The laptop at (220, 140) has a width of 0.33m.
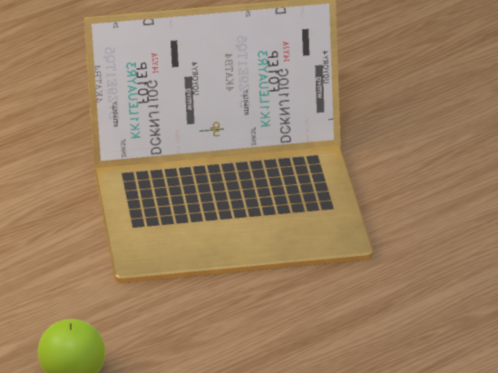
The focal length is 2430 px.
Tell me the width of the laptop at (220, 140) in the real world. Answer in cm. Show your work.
Physical size = 33.0 cm, as given
There's nothing to calculate: the width is 33.0 cm.
